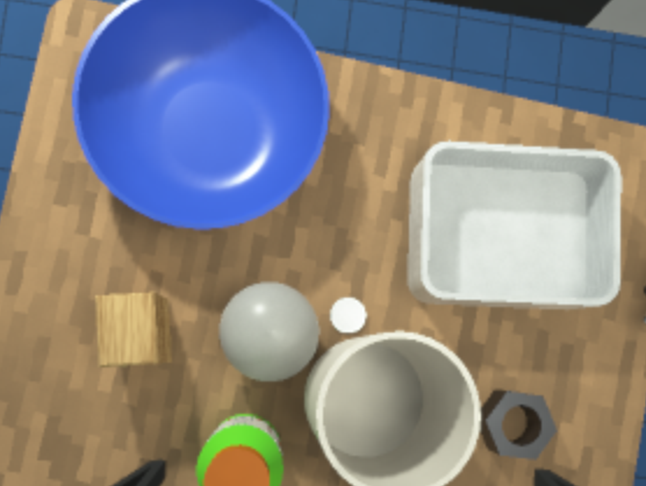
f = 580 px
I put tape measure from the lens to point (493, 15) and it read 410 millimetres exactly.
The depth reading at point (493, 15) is 410 millimetres.
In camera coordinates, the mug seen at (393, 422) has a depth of 348 millimetres.
